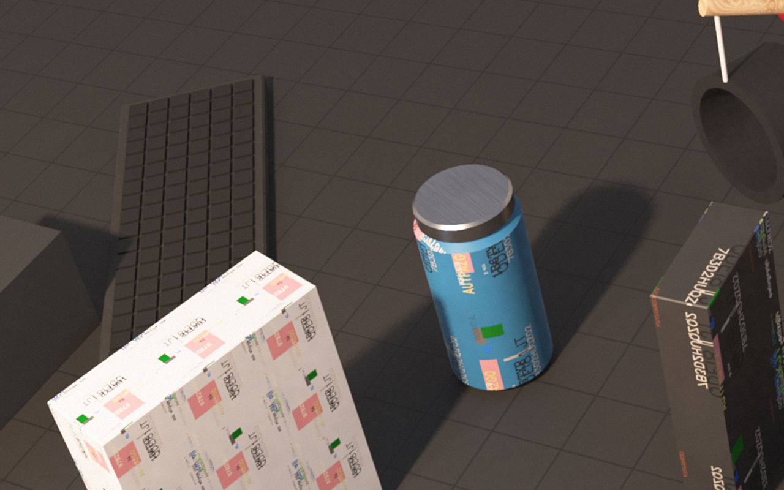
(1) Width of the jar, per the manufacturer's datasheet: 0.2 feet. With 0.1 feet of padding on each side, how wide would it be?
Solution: 0.4 feet
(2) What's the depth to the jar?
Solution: around 3.6 feet
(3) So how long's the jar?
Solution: around 0.4 feet
